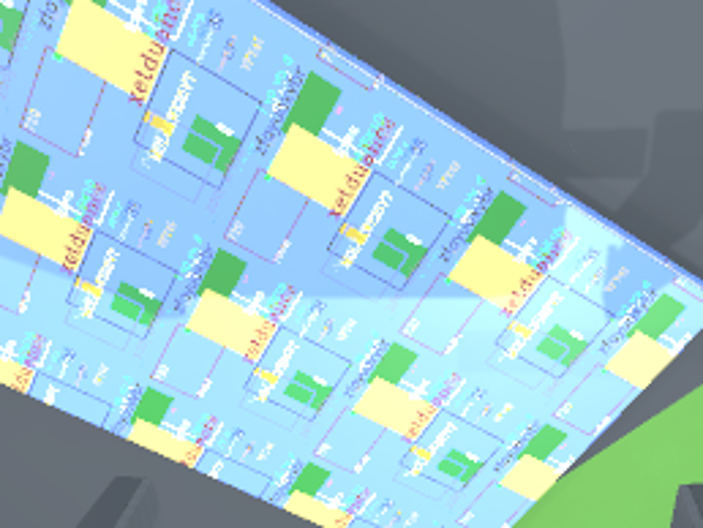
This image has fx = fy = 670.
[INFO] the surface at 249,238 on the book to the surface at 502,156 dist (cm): 7
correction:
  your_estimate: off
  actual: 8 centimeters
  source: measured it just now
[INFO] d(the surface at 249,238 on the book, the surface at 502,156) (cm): 8
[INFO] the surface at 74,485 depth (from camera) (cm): 28
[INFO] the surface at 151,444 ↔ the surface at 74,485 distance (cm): 6
